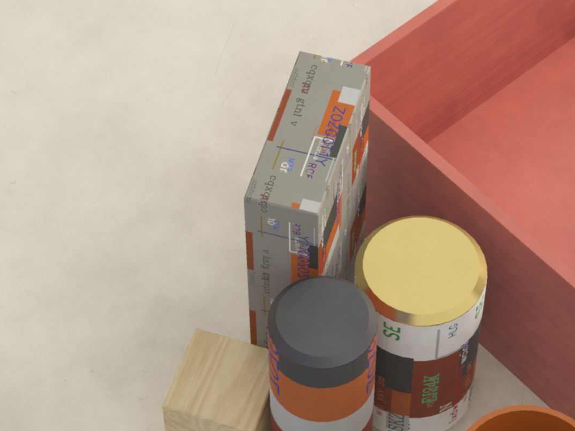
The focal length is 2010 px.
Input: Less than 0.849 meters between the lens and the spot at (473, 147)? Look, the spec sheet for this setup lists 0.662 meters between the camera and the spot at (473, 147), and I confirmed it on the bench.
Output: yes
